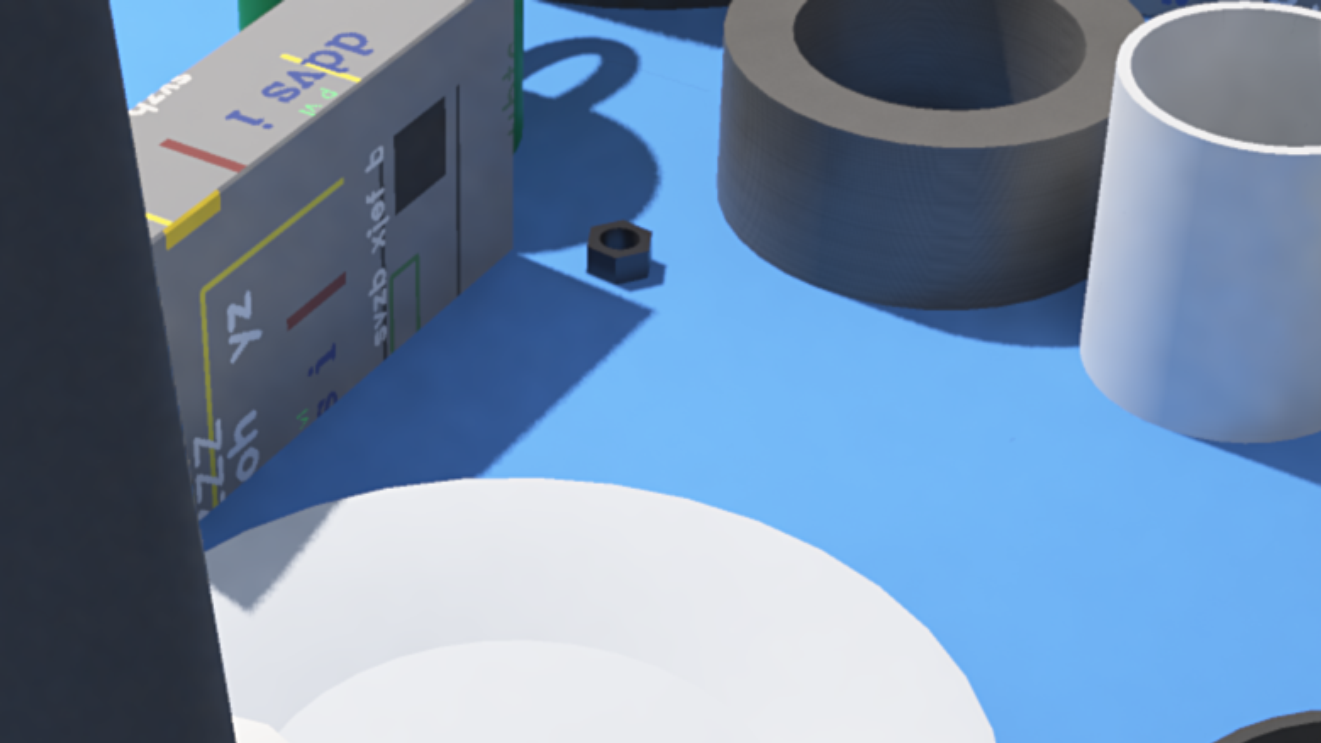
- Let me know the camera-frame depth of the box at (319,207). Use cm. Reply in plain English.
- Maybe 77.6 cm.
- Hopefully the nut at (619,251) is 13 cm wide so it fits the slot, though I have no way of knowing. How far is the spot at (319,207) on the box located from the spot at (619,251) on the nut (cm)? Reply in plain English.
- About 10.6 cm apart.
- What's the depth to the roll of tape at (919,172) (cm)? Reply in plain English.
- I'd estimate 82.8 cm.
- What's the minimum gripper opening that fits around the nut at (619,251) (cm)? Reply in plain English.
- 1.6 cm wide.
